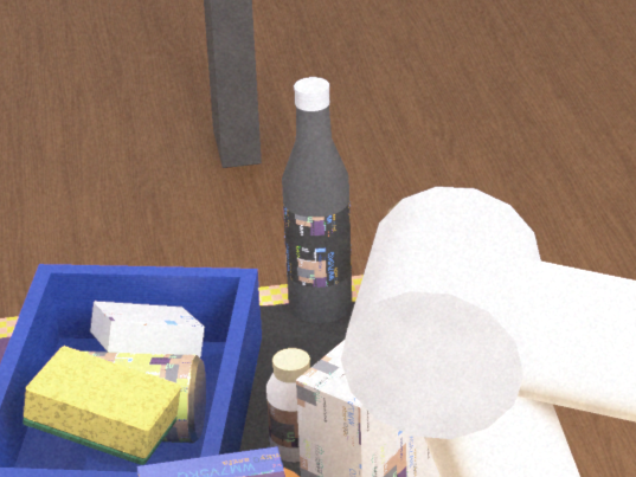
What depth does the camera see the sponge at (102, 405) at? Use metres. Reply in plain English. I'd estimate 1.43 metres.
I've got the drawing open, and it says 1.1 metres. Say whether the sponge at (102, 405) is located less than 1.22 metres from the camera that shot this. yes
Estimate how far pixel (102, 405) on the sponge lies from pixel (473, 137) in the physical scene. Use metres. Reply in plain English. 1.89 metres
